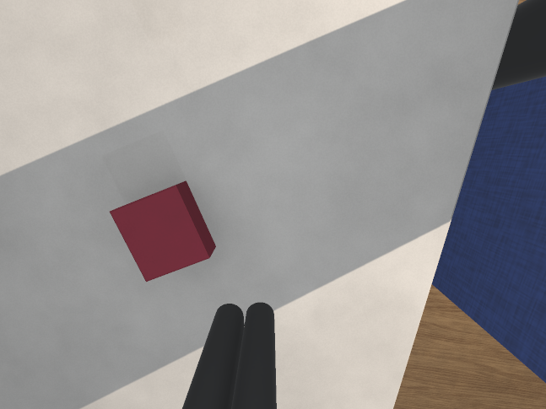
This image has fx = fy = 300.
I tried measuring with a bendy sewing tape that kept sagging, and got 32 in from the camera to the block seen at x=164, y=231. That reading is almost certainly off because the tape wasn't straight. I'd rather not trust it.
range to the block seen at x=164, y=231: 6 in
